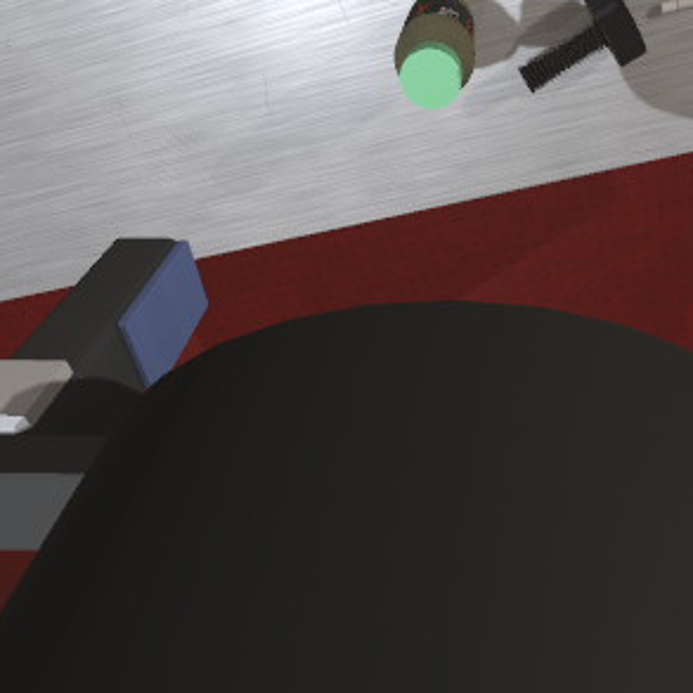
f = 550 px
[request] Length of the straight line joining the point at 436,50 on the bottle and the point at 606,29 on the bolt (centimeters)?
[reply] 11.1 centimetres.
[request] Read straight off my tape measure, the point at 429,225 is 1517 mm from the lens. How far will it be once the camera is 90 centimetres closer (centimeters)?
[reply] 61.7 centimetres.
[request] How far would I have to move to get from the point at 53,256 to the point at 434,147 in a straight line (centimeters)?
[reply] 33.5 centimetres.
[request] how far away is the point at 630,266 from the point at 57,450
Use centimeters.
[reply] 167 centimetres.
